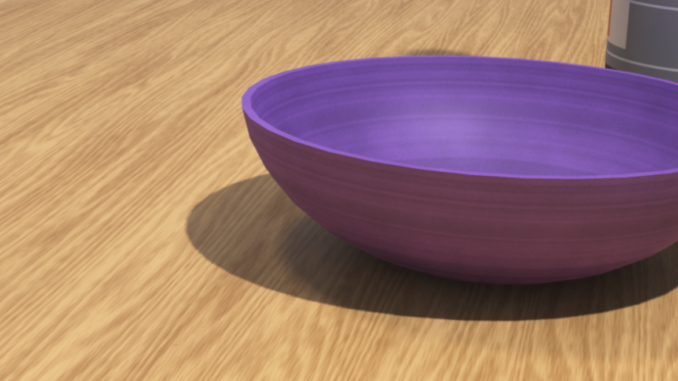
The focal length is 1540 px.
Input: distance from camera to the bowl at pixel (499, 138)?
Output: It's roughly 0.589 m from the lens.
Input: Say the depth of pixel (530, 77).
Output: The depth is 0.593 m.
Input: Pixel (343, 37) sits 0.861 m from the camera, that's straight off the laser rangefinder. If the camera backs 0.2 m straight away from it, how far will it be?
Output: Going by the figure you gave, it's 1.061 m.
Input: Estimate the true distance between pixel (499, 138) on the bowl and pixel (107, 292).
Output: 0.177 m
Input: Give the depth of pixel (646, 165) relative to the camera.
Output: It's 0.542 m away.
